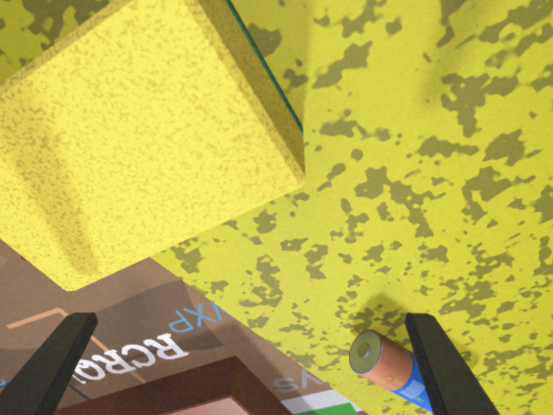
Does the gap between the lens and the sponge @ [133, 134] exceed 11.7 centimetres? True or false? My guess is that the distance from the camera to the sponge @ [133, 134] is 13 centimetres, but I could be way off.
False.
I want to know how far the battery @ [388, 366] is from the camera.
Somewhere near 17.6 centimetres.
